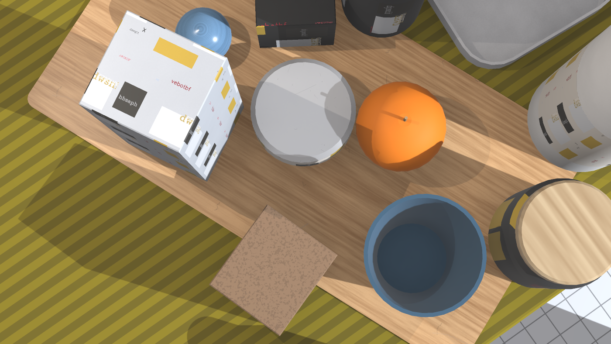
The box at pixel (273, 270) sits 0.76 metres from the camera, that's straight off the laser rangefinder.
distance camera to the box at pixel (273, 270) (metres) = 0.76
